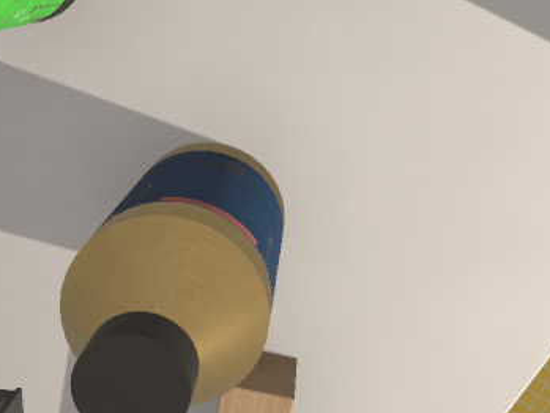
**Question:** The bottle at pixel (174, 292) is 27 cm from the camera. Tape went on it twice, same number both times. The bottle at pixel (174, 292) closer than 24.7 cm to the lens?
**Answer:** No.

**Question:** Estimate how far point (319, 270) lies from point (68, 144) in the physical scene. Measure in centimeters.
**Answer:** It comes to 15 cm.

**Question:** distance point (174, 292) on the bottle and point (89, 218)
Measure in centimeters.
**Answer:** 16.9 cm

